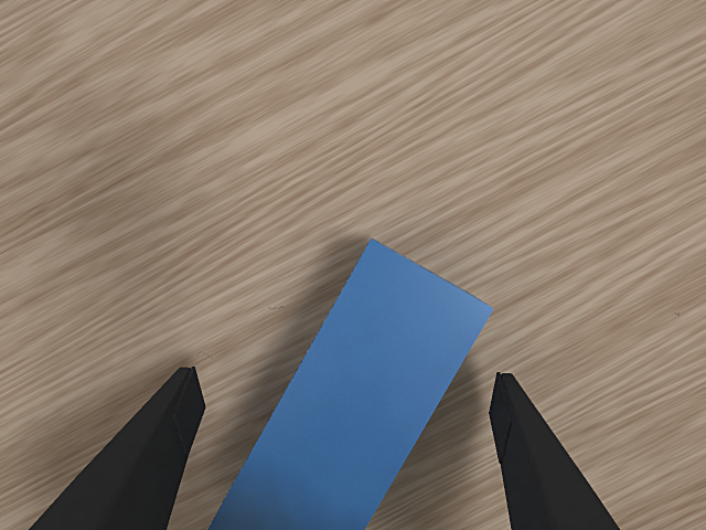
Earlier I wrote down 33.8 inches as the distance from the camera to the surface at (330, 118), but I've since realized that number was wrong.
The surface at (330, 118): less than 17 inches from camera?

yes

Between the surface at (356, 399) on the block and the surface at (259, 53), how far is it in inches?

4.2 inches

